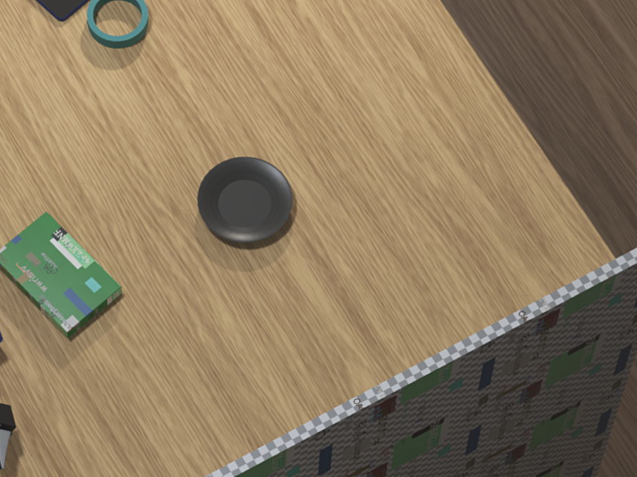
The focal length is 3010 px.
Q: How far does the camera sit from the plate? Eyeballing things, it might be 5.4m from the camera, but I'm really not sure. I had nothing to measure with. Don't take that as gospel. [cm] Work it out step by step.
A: True size ≈ 14.2 cm
Edge pixels: (197, 199), (292, 199)
Size in pixels = 292 − 197 = 95 px
Distance from the camera = focal length × true size ÷ size in pixels = 3010 × 14.2 ÷ 95 = 449.9 cm
